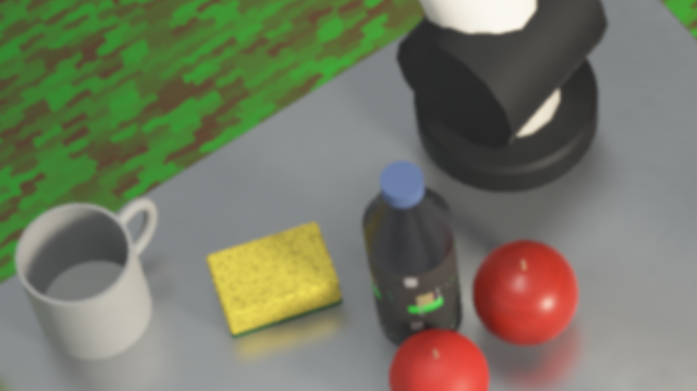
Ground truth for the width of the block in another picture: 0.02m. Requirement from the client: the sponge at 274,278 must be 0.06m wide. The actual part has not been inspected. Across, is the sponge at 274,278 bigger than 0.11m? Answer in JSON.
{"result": false}
